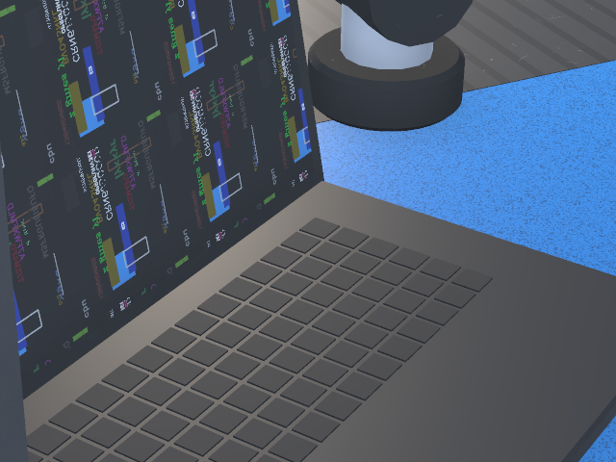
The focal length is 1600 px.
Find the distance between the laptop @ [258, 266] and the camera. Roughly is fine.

About 85 cm.

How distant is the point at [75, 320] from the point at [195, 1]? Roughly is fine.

About 17 cm.

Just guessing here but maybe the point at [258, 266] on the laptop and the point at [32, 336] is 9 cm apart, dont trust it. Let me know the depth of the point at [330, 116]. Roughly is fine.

About 102 cm.

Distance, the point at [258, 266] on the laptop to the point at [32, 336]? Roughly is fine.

About 15 cm.

